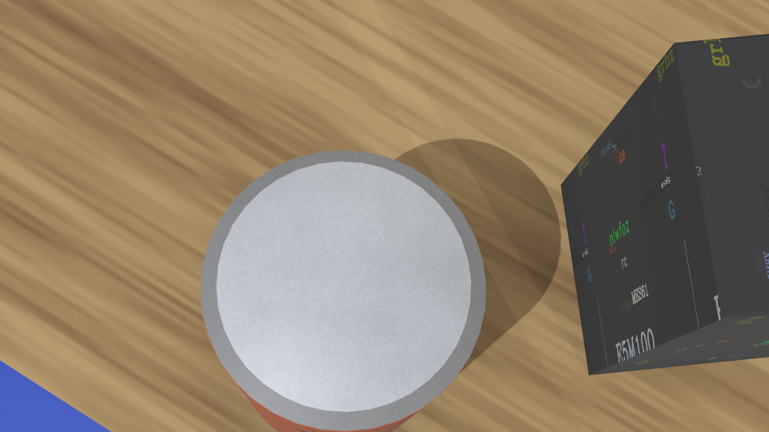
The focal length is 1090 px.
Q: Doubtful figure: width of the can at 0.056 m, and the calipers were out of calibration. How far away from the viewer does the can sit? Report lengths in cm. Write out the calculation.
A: True size ≈ 6.5 cm
Edge pixels: (230, 375), (456, 205)
Size in pixels = √((456 - 230)² + (375 - 205)²) = 283 px
Depth = focal length × true size / size in pixels = 1090 × 6.5 / 283 = 25.0 cm
